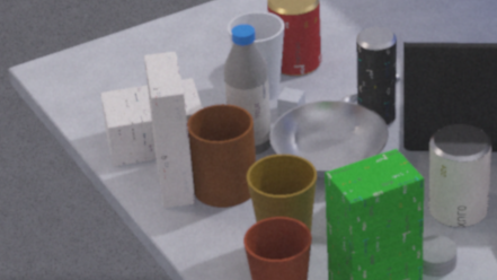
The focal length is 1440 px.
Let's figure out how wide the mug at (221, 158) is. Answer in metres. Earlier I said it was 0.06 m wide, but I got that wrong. 0.08 m wide.
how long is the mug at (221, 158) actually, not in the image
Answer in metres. Somewhere around 0.13 m.
